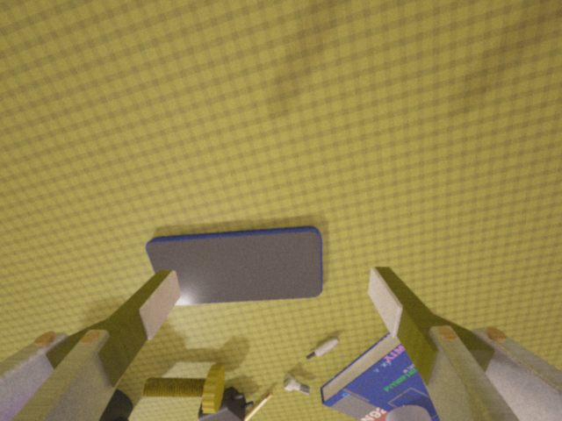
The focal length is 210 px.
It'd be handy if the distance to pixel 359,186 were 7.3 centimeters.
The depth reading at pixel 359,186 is 15.4 centimeters.
